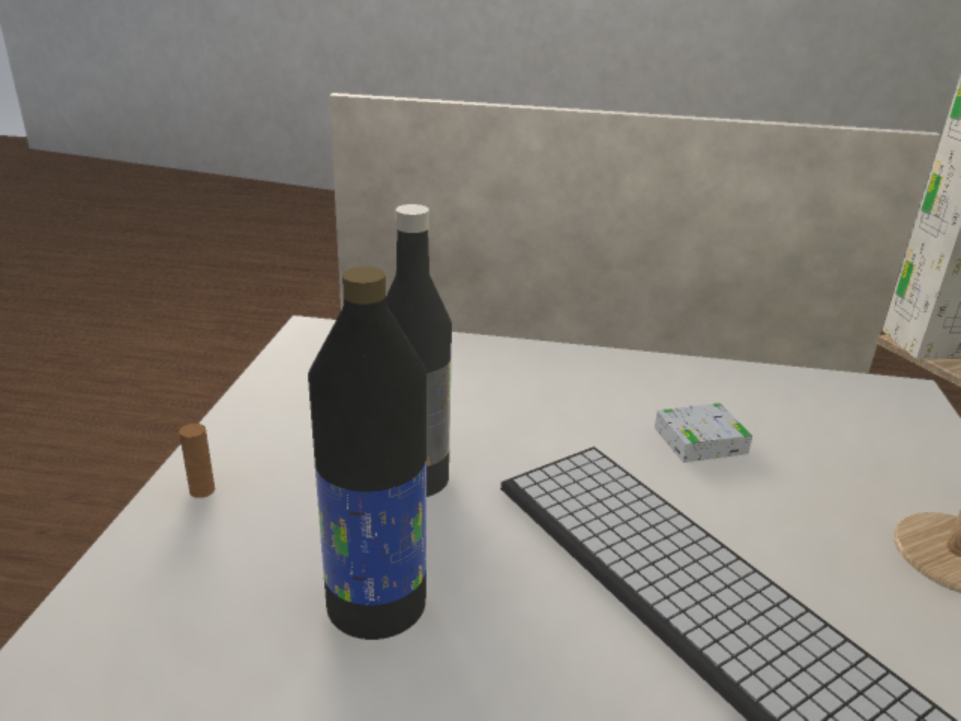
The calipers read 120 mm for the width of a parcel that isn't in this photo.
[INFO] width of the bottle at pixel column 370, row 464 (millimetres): 83
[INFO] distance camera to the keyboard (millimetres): 694
